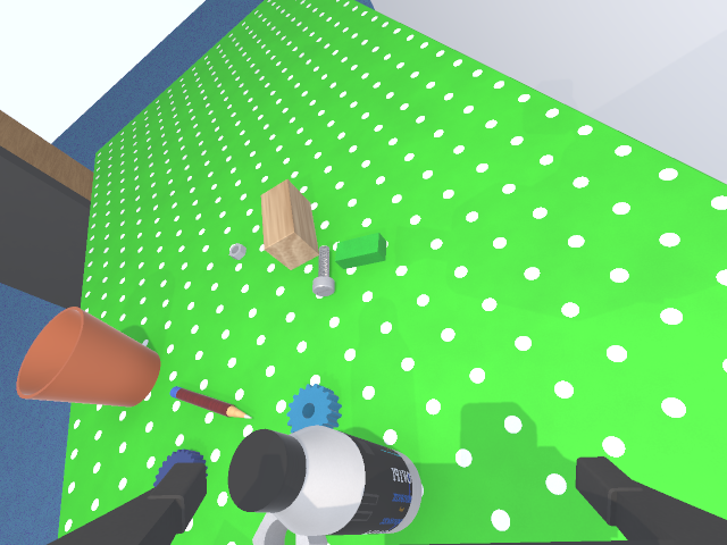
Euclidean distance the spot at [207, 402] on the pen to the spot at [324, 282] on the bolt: 0.15 metres
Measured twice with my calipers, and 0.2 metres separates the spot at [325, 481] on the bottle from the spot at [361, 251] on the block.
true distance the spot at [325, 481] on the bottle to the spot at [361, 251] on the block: 0.2 metres
